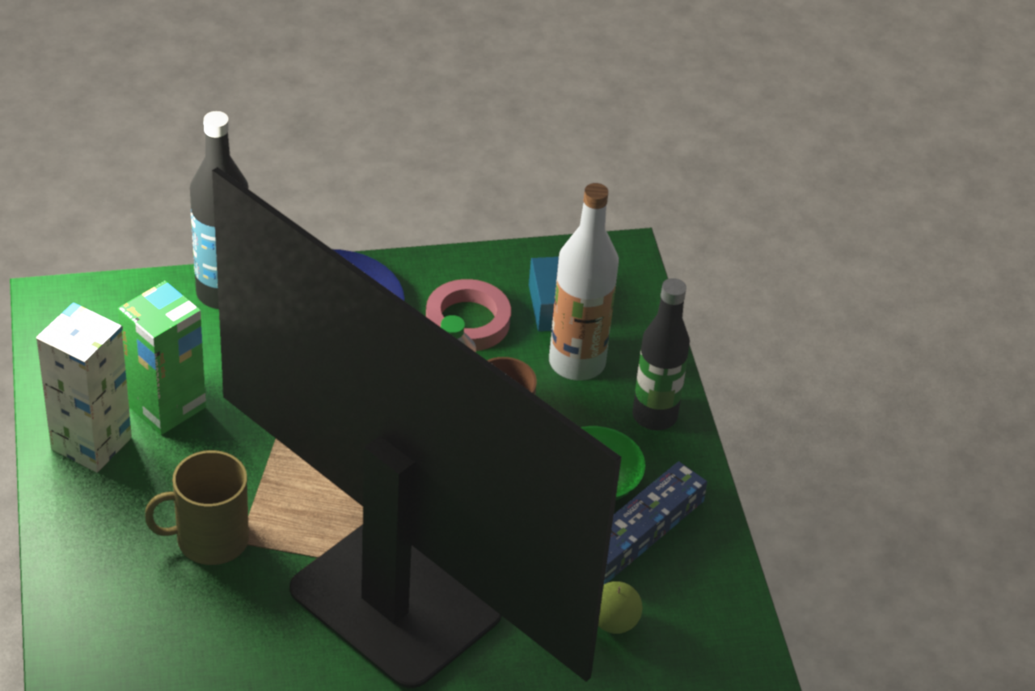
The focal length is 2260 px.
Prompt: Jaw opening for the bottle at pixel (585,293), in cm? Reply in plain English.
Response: That'd be about 7 centimetres.

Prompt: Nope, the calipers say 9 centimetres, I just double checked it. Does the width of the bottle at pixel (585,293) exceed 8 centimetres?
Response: yes

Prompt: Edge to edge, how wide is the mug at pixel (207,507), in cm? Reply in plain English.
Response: 14 centimetres wide.

